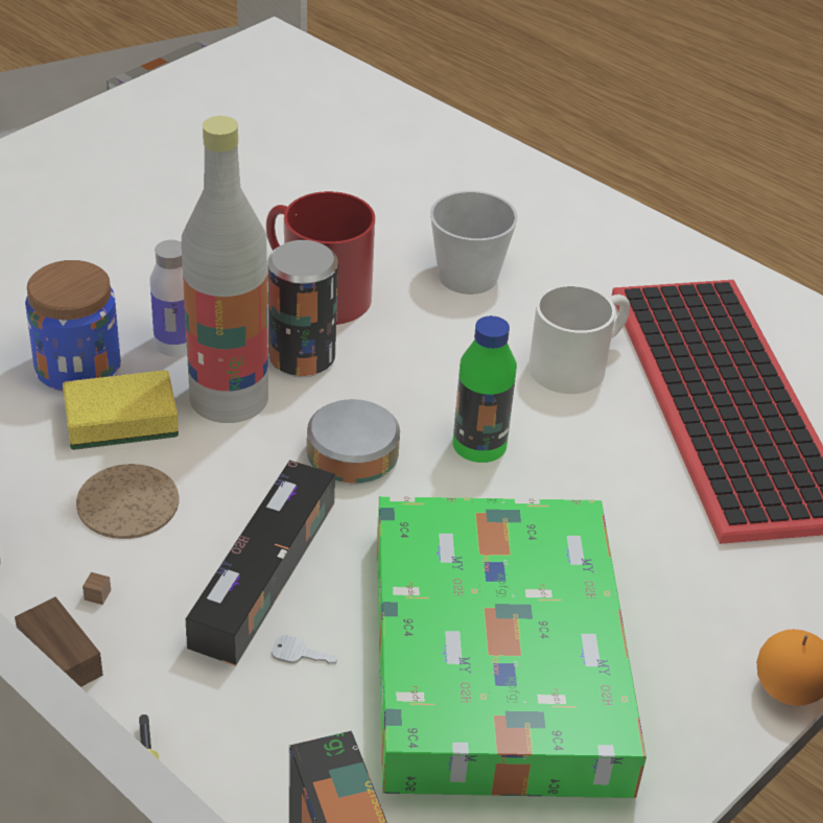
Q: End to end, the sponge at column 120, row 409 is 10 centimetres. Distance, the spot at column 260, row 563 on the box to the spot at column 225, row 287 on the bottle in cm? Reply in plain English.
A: I get 25 cm.
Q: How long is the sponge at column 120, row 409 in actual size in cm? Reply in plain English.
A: I'll go with the given 10 cm.
